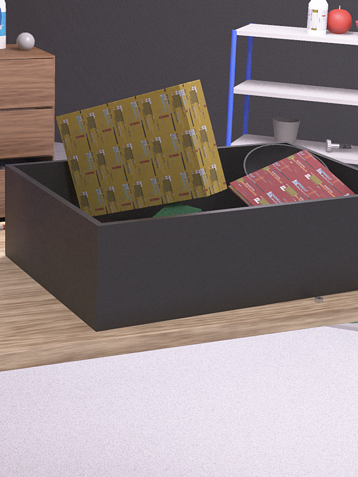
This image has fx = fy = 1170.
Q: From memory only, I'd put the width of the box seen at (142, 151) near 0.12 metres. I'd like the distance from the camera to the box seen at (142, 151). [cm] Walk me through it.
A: Actual size: about 18.8 cm
Edge pixels: (127, 98), (155, 205)
Size in pixels = sqrt((155 - 127)^2 + (205 - 98)^2) = 111 px
Distance = focal length * actual size / size in pixels = 1170 * 18.8 / 111 = 198.2 cm
